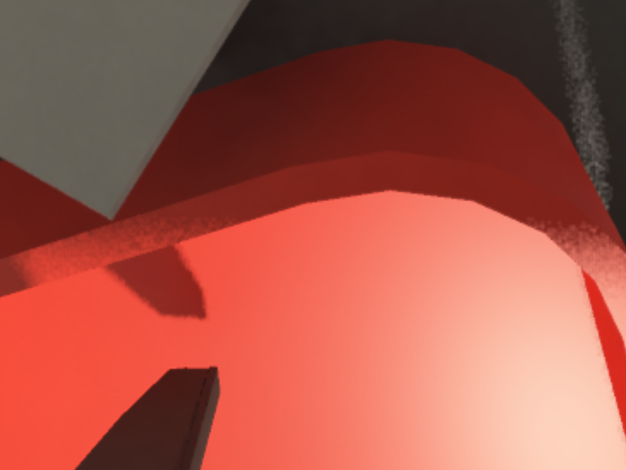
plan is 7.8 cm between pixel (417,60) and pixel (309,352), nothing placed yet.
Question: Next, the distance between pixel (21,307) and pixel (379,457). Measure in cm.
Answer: Around 7.2 cm.

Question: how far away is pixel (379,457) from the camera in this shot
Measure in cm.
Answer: Around 15.6 cm.

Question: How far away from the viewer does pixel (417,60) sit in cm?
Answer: Around 11.1 cm.

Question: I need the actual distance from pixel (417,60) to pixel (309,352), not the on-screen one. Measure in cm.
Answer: Around 5.8 cm.

